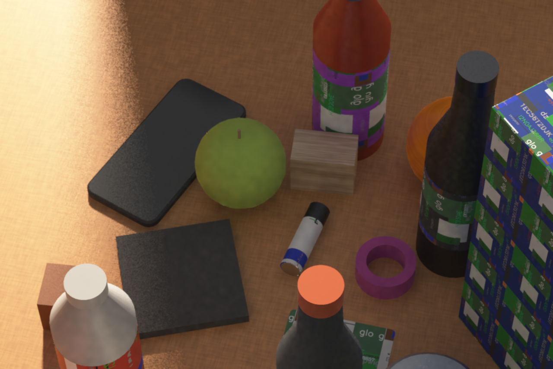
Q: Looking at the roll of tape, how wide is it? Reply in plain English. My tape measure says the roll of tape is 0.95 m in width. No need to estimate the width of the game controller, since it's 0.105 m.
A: That 0.95 m doesn't fit this picture. I'd estimate 0.048 m.
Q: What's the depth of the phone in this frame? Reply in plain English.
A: 1.358 m, roughly.
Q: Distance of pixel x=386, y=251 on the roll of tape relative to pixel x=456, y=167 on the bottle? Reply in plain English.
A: It comes to 0.144 m.
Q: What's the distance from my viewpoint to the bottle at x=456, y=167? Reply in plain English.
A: I'd say 1.176 m.
